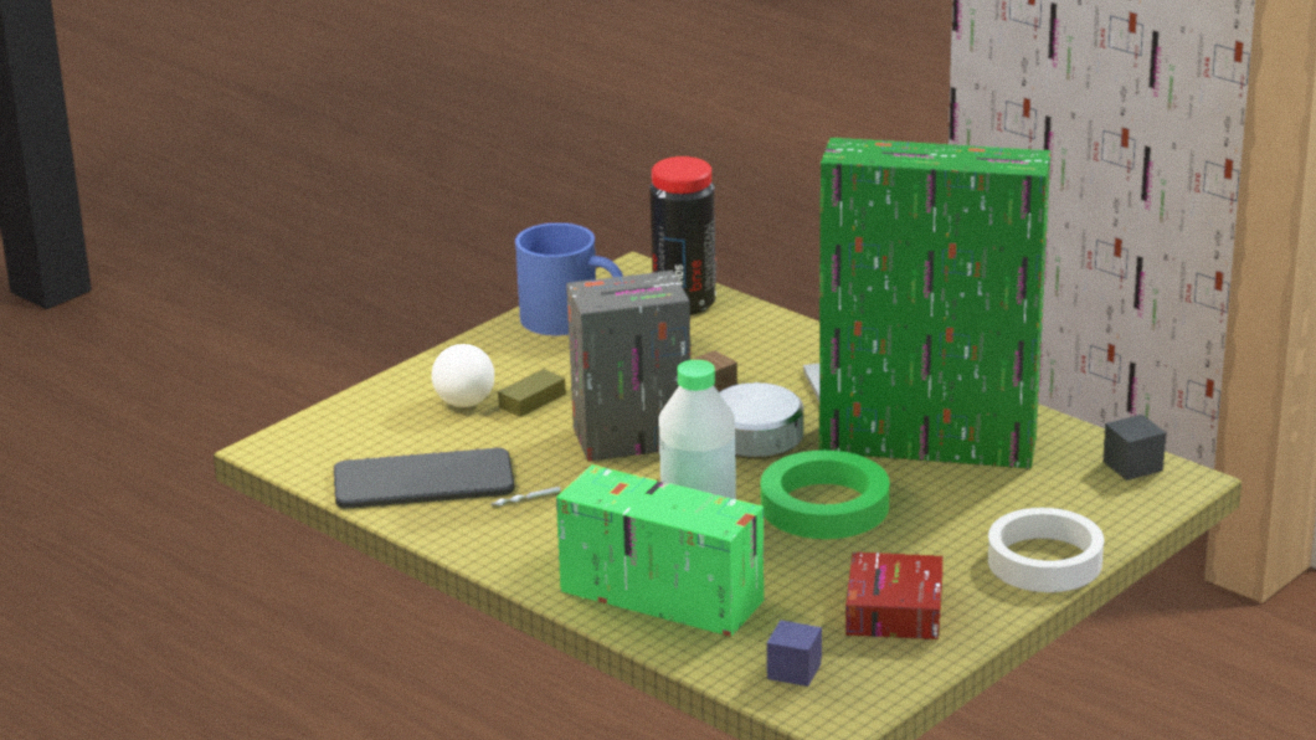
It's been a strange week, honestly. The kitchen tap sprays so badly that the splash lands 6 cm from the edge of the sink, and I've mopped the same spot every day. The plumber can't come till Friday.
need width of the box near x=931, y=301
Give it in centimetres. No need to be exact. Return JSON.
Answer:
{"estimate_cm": 19}
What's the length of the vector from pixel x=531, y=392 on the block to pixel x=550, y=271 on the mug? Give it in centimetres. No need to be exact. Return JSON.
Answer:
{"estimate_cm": 16}
